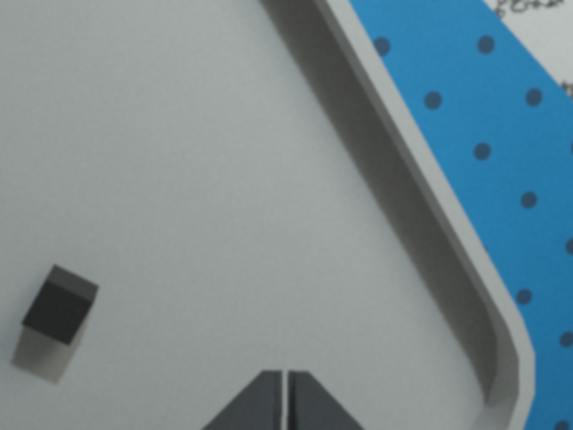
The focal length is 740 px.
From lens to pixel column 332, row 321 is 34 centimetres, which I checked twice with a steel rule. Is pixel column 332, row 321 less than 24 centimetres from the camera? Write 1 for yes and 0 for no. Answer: 0
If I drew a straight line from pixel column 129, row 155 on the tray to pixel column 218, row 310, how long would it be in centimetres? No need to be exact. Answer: about 8 centimetres
